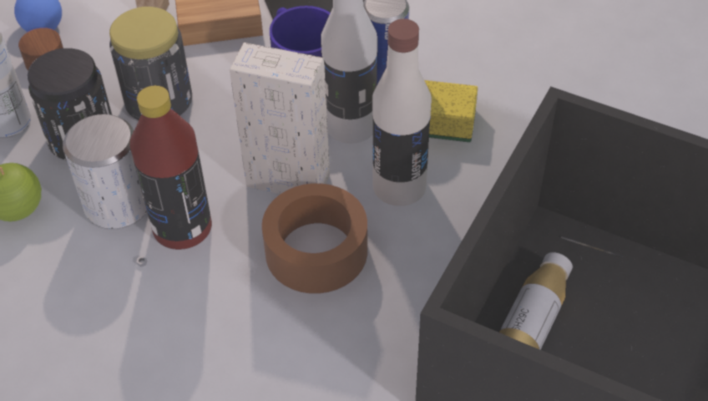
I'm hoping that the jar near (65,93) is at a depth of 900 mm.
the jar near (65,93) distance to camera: 1147 mm.
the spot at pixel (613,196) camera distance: 1108 mm.
